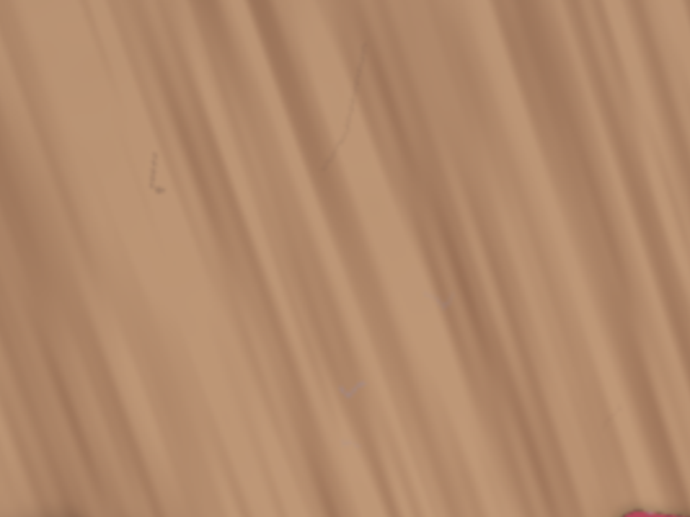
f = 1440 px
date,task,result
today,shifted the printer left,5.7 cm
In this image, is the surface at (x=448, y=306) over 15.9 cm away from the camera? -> Yes.
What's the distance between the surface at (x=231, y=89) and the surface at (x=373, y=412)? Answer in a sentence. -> The distance from the surface at (x=231, y=89) to the surface at (x=373, y=412) is 5.6 cm.
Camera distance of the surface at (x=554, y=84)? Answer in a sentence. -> Relative to the camera, the surface at (x=554, y=84) sits at a depth of 23 cm.
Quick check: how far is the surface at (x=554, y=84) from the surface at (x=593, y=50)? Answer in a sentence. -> The vector from the surface at (x=554, y=84) to the surface at (x=593, y=50) has a length of 0.8 cm.
